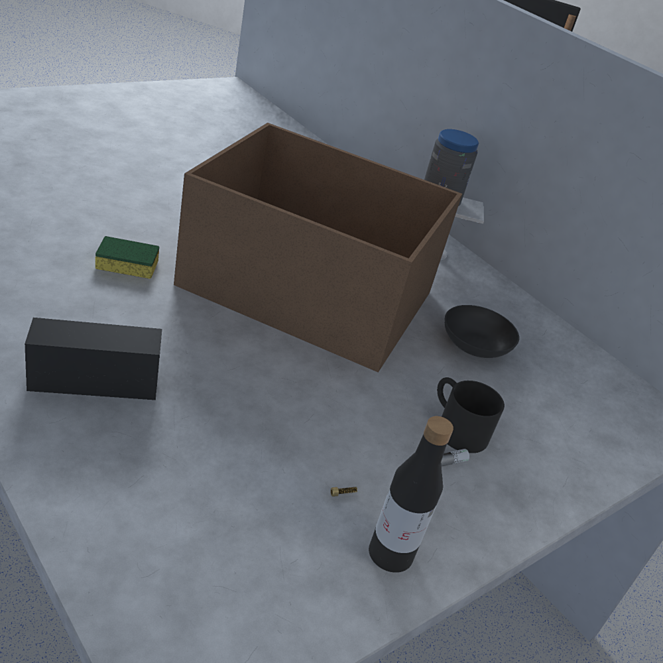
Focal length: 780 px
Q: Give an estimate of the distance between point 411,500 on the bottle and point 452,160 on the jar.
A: about 81 cm
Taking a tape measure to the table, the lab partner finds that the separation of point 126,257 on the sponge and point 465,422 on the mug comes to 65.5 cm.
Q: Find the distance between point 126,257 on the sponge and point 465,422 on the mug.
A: 65.5 cm
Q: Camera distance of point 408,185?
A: about 144.7 cm
